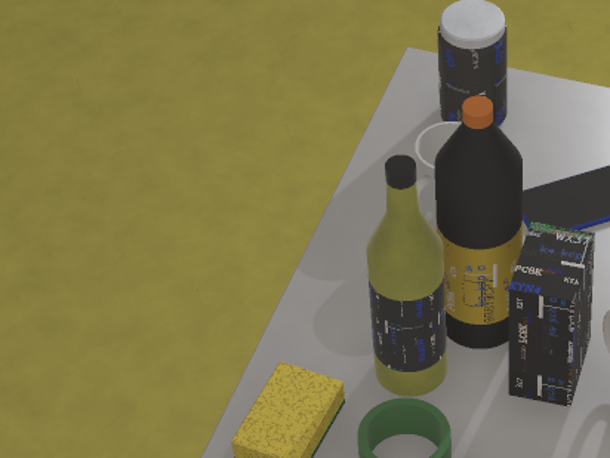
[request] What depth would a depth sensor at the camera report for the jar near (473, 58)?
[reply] 2.37m
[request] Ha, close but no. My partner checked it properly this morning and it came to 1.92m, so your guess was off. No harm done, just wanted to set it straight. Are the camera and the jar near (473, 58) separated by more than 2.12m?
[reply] nope
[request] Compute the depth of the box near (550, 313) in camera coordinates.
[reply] 1.69m
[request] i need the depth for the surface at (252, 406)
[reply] 1.75m
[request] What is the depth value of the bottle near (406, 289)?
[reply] 1.69m
